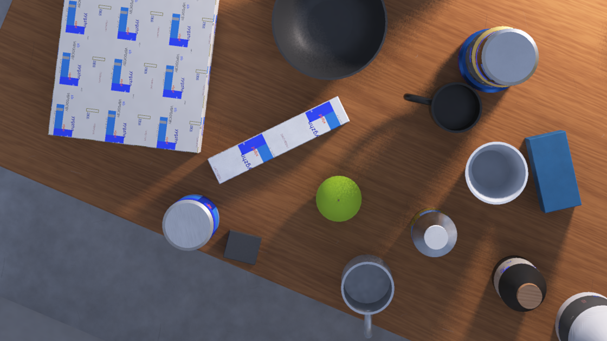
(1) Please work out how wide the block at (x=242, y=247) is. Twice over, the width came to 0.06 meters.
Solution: 0.06 meters
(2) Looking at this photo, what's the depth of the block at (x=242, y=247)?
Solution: 3.61 meters
